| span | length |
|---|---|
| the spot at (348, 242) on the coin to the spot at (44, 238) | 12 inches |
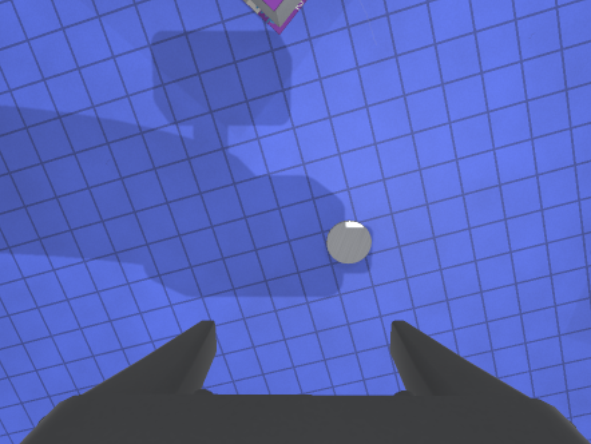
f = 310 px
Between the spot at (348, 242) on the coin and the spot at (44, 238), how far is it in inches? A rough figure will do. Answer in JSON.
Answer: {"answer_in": 12}
